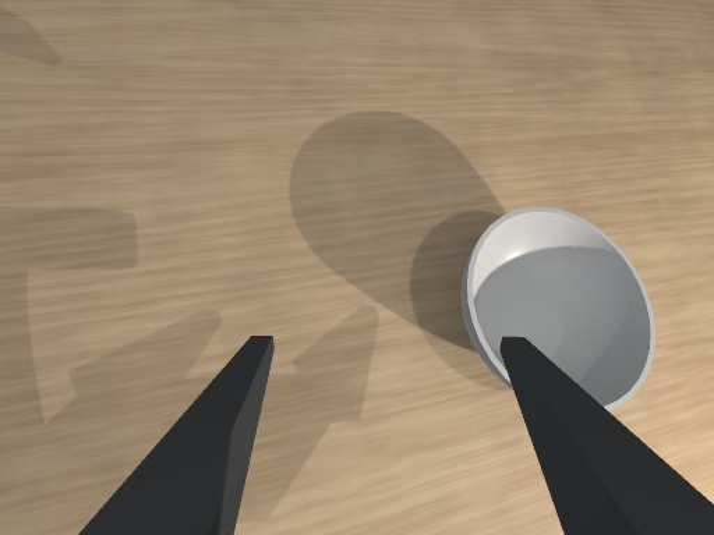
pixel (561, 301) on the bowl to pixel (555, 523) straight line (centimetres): 12
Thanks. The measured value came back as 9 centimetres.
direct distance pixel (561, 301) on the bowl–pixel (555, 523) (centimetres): 9
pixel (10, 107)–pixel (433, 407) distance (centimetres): 21
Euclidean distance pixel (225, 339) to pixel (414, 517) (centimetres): 10
